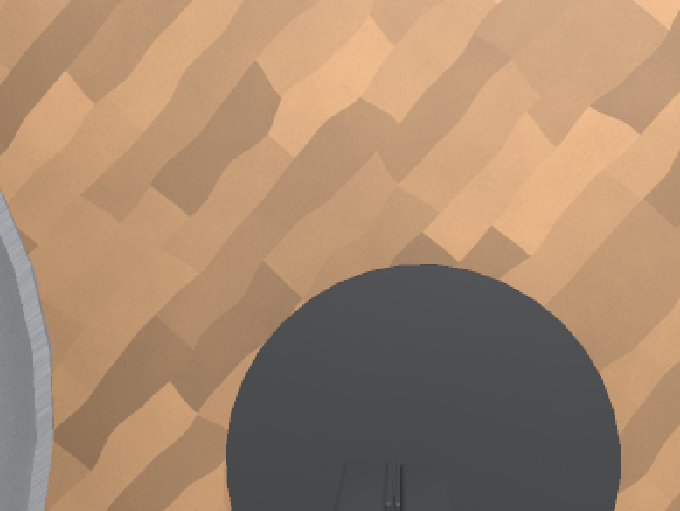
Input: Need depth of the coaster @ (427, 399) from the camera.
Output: Around 149 millimeters.
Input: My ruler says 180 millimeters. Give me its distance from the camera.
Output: 180 millimeters.
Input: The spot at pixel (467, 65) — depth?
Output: Depth: 178 millimeters.
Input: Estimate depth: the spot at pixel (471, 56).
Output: The camera is 178 millimeters from the spot at pixel (471, 56).
